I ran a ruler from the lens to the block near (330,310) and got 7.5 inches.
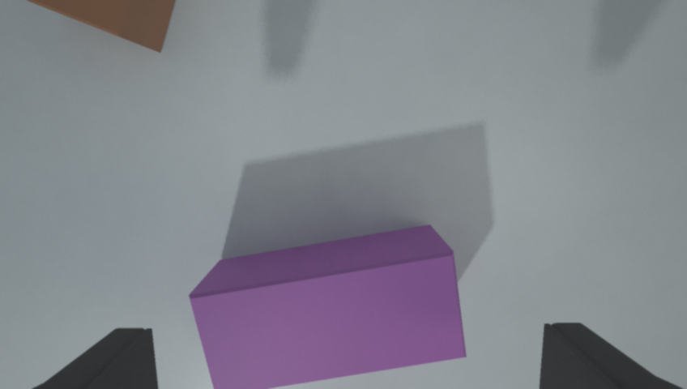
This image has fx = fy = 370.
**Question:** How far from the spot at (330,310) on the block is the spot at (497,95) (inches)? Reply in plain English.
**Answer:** Straight-line distance, the spot at (330,310) on the block to the spot at (497,95): 6.2 inches.

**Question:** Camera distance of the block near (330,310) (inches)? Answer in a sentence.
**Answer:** The z-distance from the camera to the block near (330,310) is 7.5 inches.

